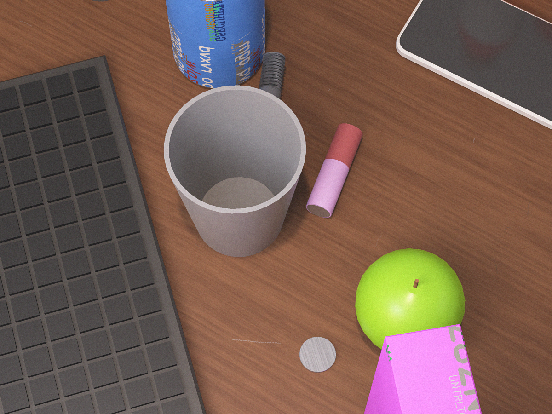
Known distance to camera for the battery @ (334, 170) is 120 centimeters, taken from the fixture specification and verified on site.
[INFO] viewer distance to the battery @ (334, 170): 120 centimeters.
